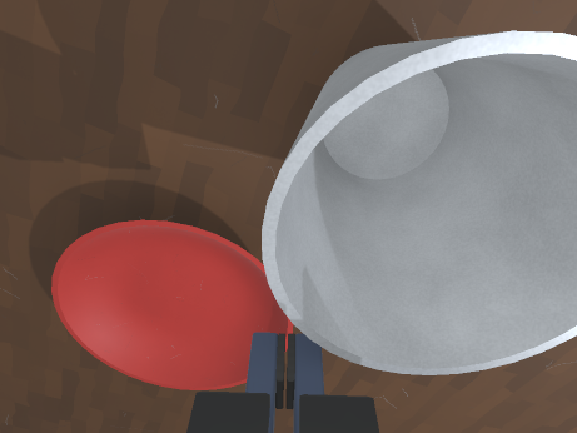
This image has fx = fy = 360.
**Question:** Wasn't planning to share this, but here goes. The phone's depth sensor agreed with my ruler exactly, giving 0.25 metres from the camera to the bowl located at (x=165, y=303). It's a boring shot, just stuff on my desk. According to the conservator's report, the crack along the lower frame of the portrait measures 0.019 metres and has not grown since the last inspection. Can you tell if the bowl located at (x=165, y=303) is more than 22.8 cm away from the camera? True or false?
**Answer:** true

